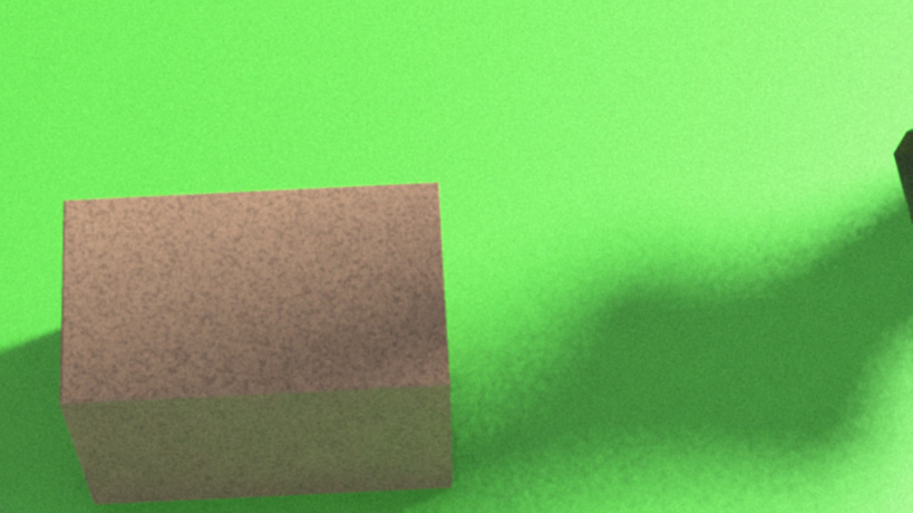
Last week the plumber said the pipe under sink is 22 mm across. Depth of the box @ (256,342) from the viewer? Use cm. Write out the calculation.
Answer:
Physical size ≈ 11.8 cm
Edge pixels: (60, 353), (447, 334)
Apparent size = √((447 - 60)² + (353 - 334)²) = 387 px
Focal length ≈ 2670 px
Distance from the camera = focal length · physical size / apparent size = 2670 · 11.8 / 387 = 81.4 cm
